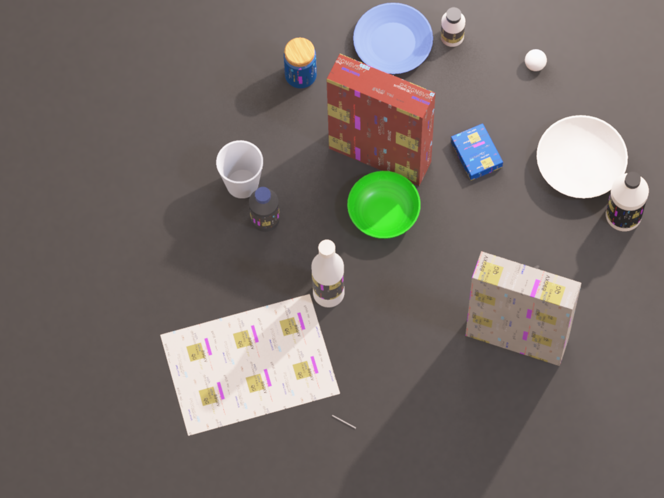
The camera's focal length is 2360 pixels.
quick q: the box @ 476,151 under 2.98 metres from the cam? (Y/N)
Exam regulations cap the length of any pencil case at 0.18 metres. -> N.
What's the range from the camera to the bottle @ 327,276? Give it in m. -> Roughly 4.4 metres.
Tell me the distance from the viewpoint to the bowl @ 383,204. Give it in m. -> Its depth is about 4.62 metres.
